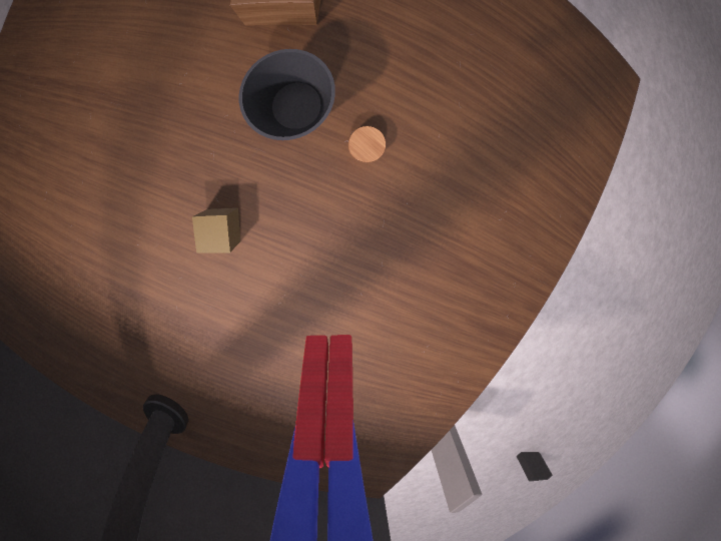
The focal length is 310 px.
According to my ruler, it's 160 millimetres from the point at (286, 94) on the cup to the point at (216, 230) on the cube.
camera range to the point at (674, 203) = 1221 millimetres
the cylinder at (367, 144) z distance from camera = 290 millimetres
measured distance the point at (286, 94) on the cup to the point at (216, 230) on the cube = 160 millimetres
